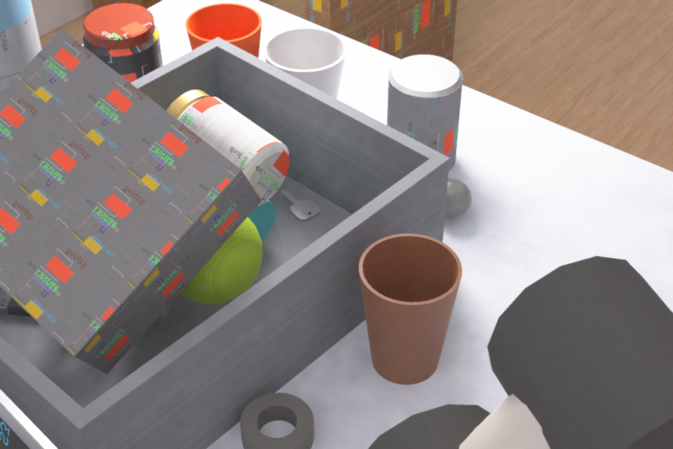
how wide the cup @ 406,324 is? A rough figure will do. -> approx. 7 centimetres
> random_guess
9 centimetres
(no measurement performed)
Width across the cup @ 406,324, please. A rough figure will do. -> approx. 7 centimetres
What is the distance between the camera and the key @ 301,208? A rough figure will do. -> approx. 105 centimetres
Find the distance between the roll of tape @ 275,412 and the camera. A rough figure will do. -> approx. 85 centimetres
